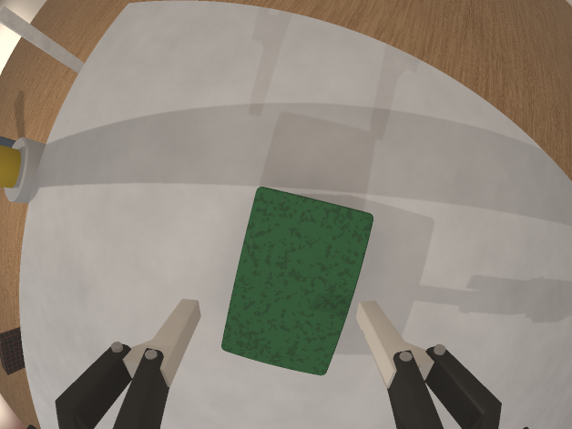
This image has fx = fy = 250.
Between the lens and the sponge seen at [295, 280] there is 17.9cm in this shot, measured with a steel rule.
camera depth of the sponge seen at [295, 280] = 17.9cm
